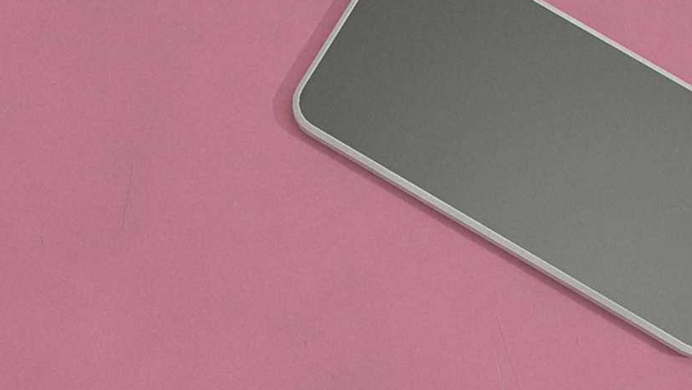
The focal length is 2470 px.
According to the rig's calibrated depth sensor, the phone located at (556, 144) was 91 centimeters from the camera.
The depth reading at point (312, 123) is 91 centimeters.
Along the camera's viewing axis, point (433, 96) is 91 centimeters out.
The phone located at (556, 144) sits 91 centimeters from the camera.
